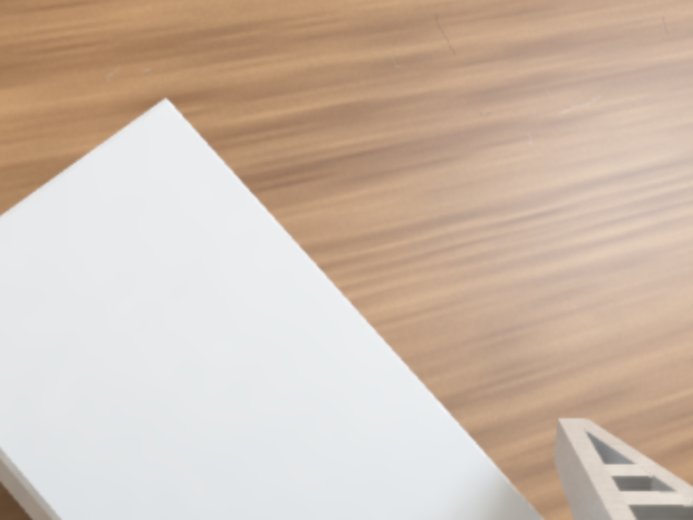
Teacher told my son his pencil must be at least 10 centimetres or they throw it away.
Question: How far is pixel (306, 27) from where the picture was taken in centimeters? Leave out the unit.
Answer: 19.6

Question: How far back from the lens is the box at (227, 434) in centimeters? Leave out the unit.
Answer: 13.8

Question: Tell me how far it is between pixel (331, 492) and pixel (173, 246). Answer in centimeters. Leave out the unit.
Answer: 4

